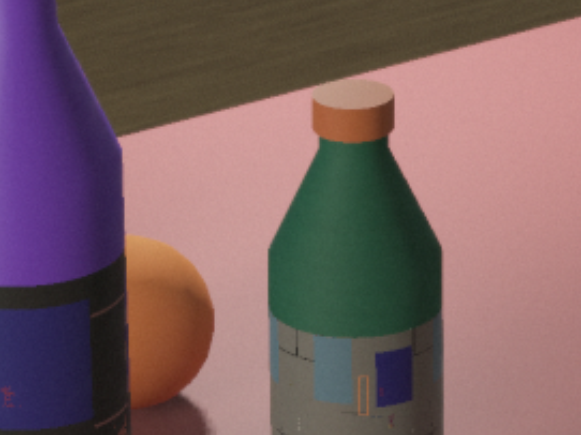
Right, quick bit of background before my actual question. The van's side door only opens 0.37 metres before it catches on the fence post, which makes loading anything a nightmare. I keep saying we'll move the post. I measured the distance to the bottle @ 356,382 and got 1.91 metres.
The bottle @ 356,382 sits 1.91 metres from the camera.
